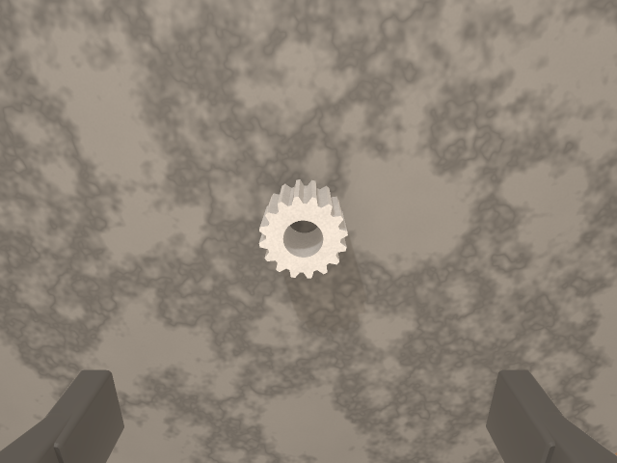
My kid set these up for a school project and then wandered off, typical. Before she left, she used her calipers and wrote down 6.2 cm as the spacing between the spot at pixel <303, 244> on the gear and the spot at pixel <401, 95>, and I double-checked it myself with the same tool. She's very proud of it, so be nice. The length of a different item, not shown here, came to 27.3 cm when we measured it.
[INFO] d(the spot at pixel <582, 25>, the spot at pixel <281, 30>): 9.6 cm
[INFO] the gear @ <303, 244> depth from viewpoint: 13.8 cm
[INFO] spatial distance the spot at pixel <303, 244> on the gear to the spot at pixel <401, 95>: 6.2 cm
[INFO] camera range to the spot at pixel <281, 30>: 12.2 cm
